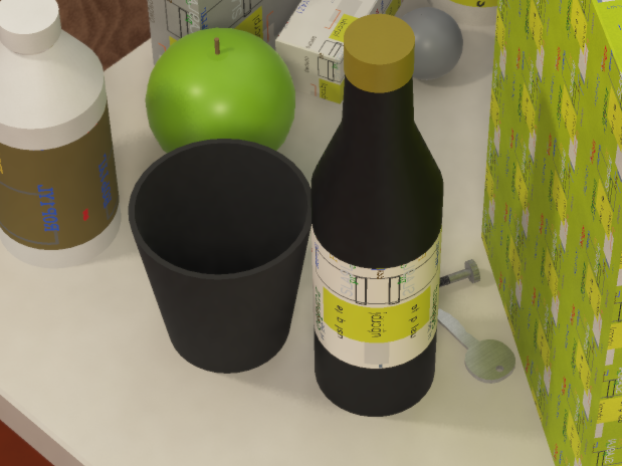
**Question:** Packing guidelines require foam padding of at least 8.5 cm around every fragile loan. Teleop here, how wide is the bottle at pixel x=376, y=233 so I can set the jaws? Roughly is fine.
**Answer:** roughly 6 cm

